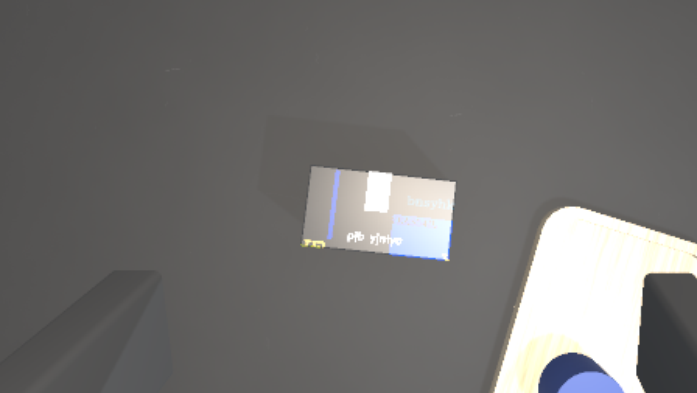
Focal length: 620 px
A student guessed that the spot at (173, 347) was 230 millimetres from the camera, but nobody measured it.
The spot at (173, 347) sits 404 millimetres from the camera.
